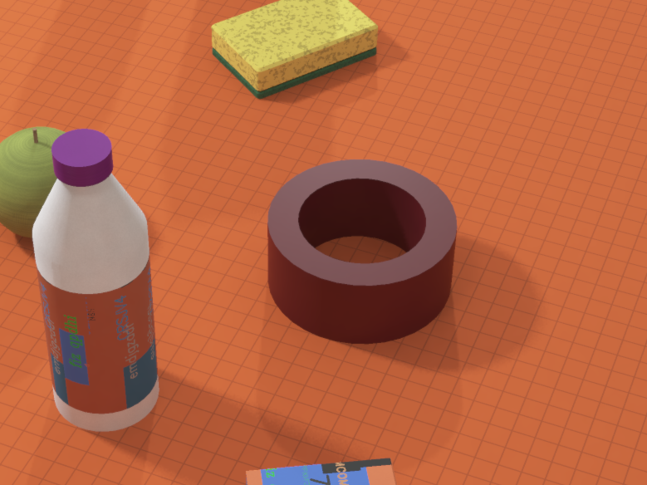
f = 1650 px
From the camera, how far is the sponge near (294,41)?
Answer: The sponge near (294,41) has a depth from the camera of 1150 millimetres.
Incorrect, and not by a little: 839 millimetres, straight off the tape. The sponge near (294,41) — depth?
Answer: The camera sees the sponge near (294,41) at a depth of 839 millimetres.
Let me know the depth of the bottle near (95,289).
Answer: Measured from the camera, the bottle near (95,289) is 615 millimetres away.
